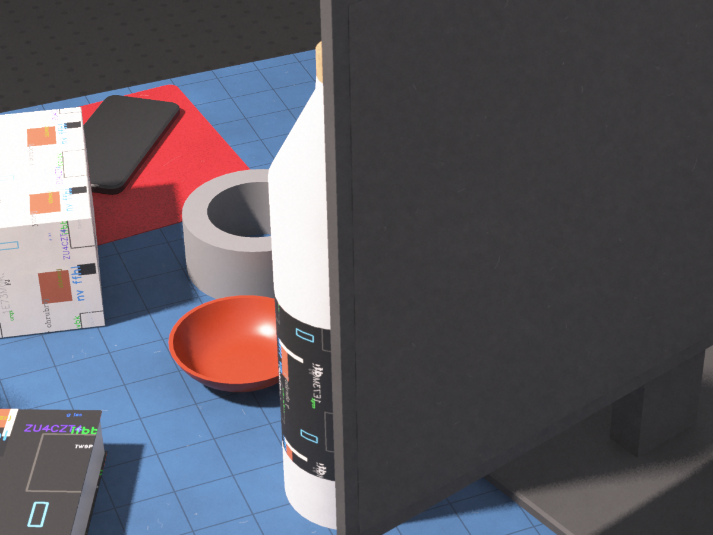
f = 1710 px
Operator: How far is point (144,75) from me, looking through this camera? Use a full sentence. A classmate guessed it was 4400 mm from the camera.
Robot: The scene depth at point (144,75) is 3293 mm.
